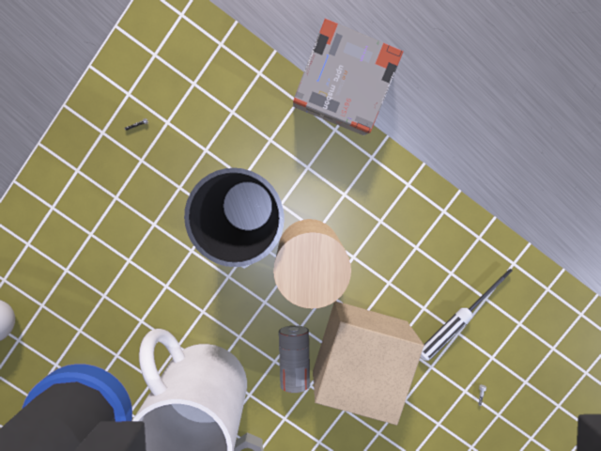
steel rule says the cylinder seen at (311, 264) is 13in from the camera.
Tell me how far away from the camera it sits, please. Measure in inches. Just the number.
13
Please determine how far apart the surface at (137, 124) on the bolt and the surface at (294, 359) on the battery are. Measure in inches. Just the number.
9.2
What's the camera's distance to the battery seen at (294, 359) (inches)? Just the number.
15.7
